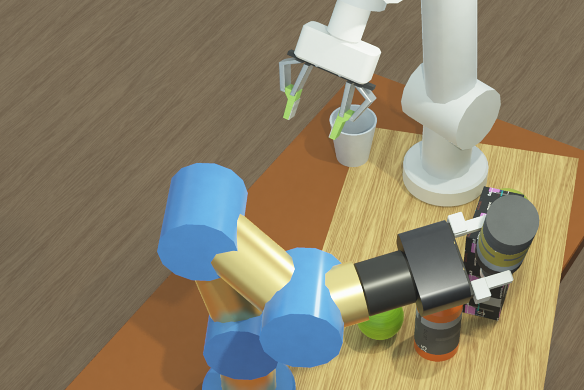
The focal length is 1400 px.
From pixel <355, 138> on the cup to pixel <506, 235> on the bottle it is 0.67 m.
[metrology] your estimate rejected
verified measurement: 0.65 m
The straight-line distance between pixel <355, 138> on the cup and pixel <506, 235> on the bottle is 0.65 m.
